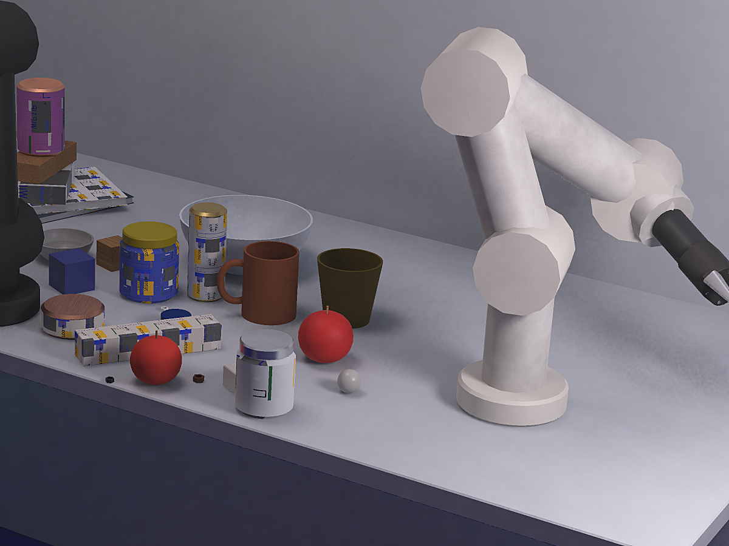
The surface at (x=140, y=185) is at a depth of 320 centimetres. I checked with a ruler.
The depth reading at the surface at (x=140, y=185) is 320 centimetres.
